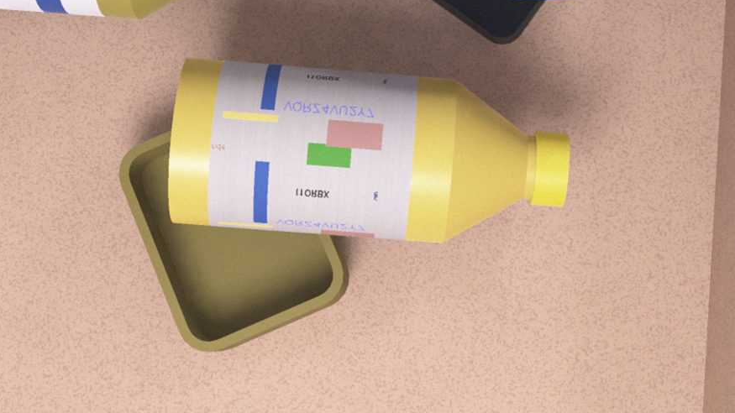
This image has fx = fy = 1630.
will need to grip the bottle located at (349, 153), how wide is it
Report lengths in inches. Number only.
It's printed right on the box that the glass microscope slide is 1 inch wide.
2.5
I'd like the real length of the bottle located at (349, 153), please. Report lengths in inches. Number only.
6.1
